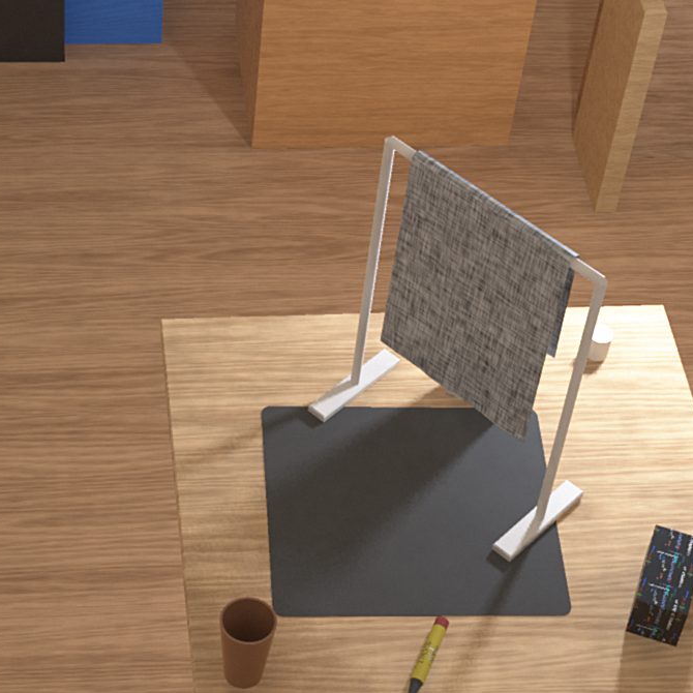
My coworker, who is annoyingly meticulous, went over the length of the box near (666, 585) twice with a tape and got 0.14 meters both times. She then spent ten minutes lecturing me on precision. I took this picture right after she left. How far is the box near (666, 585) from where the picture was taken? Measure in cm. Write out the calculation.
True span = 14.0 cm (from the question)
Edge pixels: (652, 638), (680, 532)
Span in the image = √((680 − 652)² + (638 − 532)²) = 110 px
Focal length ≈ 2040 px
Depth = focal length × true span ÷ span in the image = 2040 × 14.0 ÷ 110 = 259.6 cm
